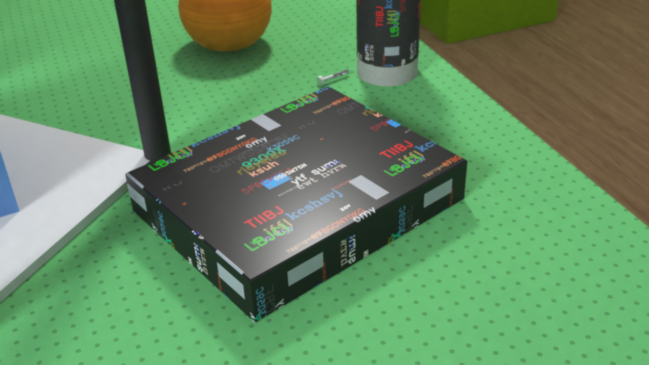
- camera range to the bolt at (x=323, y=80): 57 centimeters
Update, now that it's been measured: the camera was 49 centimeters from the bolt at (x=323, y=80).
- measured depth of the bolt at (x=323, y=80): 49 centimeters
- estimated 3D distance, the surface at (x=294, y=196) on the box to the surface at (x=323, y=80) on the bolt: 15 centimeters
